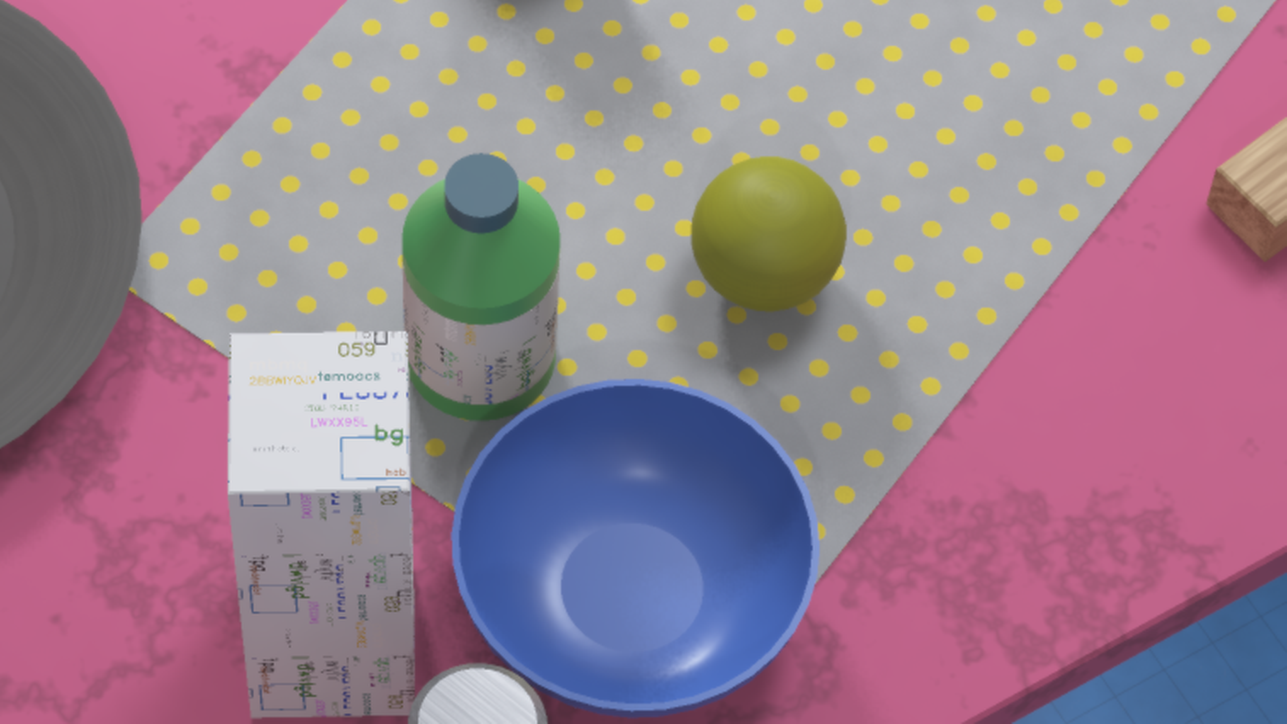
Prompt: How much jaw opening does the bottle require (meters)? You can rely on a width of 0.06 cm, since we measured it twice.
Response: Roughly 0.06 m. The 0.06 cm figure must have the wrong number or unit.

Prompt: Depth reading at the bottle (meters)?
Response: It's 1.77 m away.

